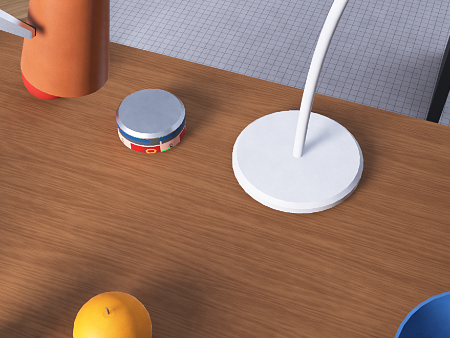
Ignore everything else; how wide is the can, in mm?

83mm

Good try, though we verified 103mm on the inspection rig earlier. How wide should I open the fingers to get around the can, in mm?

103mm

